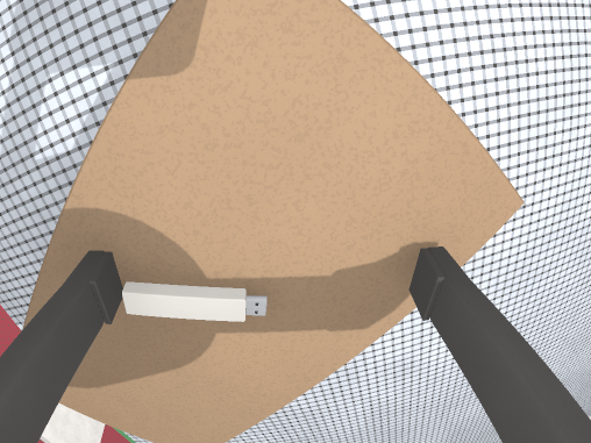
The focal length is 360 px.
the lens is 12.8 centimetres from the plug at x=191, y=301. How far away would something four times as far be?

51.2 centimetres

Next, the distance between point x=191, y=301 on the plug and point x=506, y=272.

About 27.2 centimetres

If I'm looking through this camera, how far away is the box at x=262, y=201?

About 11.8 centimetres

